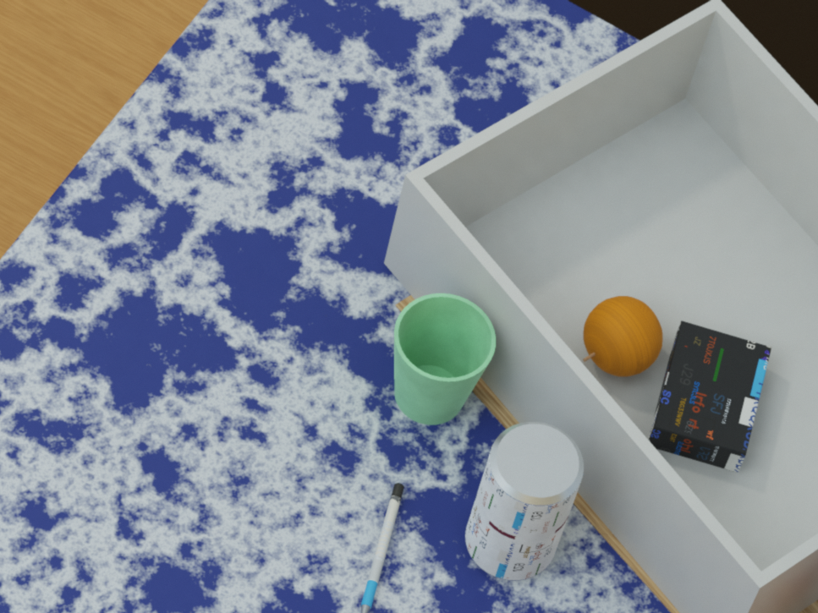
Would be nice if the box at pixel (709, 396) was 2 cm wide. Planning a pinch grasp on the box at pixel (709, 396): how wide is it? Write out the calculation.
Distance ≈ 260.6 cm
Edges: (662, 384), (756, 408)
Span in pixels = sqrt((756 - 662)^2 + (408 - 384)^2) = 97 px
Focal length ≈ 3550 px
Actual span = distance * span in pixels / focal length = 260.6 * 97 / 3550 = 7.1 cm
